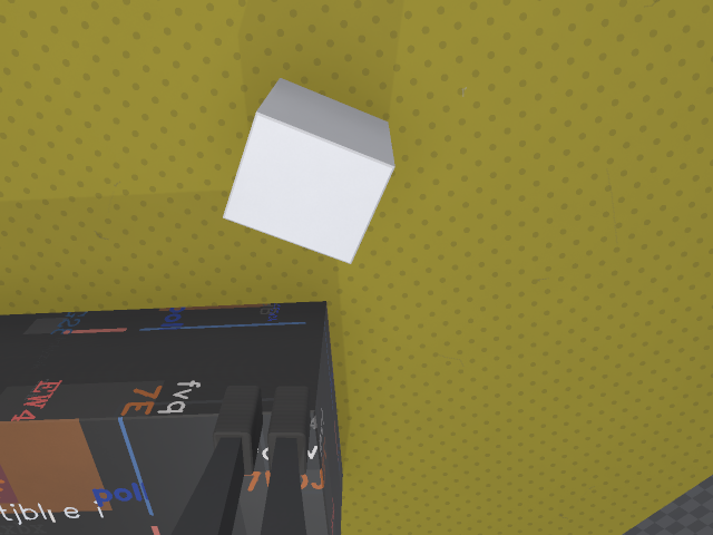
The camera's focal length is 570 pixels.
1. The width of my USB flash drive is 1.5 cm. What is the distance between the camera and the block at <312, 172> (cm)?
The block at <312, 172> has a depth from the camera of 22.4 cm.
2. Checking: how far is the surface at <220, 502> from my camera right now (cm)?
The surface at <220, 502> has a depth from the camera of 13.2 cm.
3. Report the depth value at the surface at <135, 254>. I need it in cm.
The distance between the lens and the surface at <135, 254> is 32.3 cm.
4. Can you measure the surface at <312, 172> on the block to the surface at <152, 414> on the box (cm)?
In the real scene, the surface at <312, 172> on the block and the surface at <152, 414> on the box are separated by 13.2 cm, point to point.
